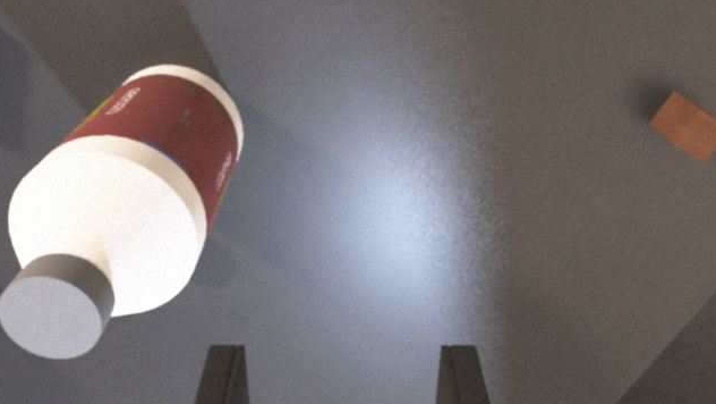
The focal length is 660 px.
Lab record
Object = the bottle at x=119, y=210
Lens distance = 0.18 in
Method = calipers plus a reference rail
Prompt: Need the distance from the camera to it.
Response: Roughly 8.5 in. The 0.18 in figure must have the wrong number or unit.

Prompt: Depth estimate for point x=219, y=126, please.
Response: 11.7 in

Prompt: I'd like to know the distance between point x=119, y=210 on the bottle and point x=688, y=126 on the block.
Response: 9.8 in

